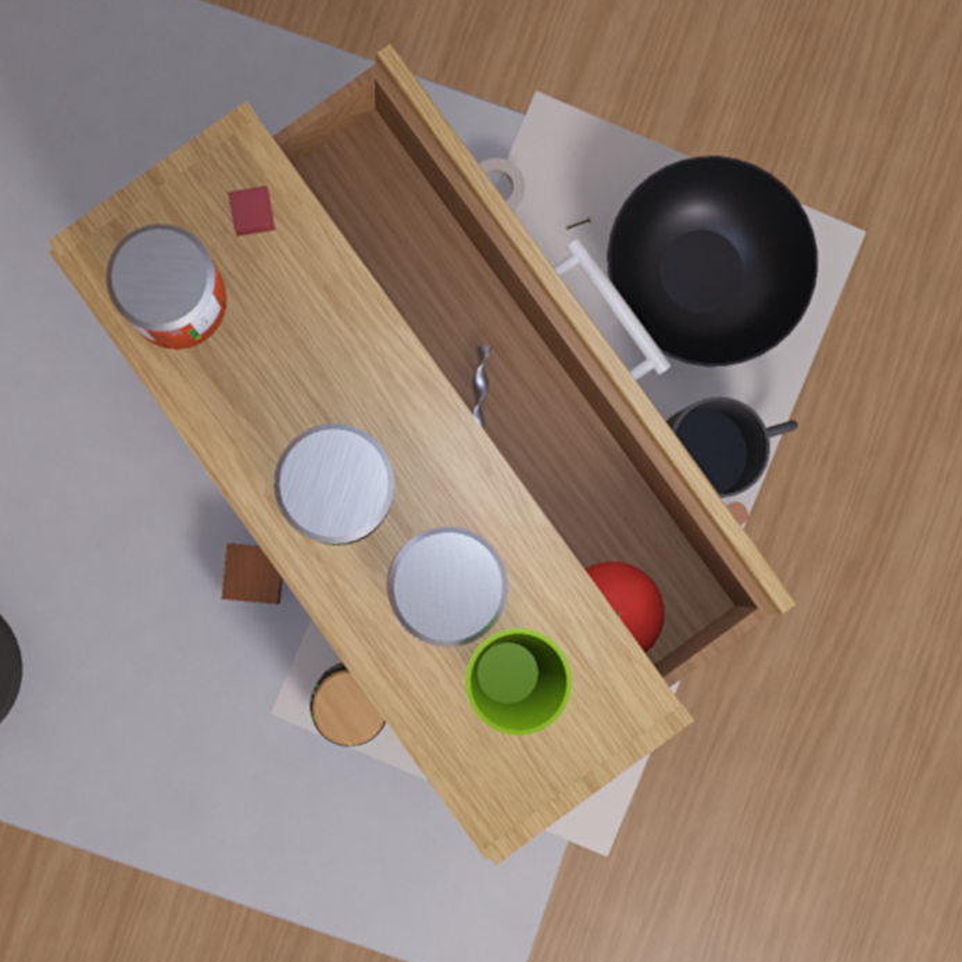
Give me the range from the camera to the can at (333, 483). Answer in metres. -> 1.35 metres
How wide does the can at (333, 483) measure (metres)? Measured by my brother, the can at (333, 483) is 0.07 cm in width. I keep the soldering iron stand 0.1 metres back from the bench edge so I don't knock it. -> That 0.07 cm doesn't fit this picture. I'd estimate 0.07 metres.
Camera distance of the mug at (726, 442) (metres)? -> 2.05 metres
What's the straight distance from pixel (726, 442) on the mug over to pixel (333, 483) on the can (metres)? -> 0.77 metres
